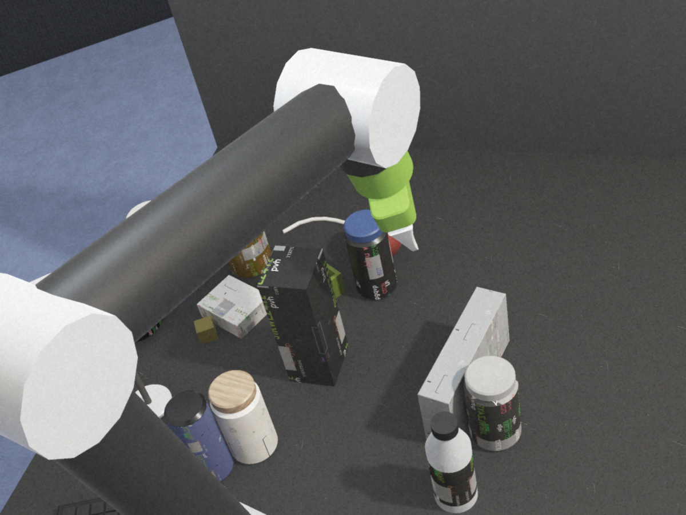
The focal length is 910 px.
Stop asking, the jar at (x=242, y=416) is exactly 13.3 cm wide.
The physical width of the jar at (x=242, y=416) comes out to 13.3 cm.
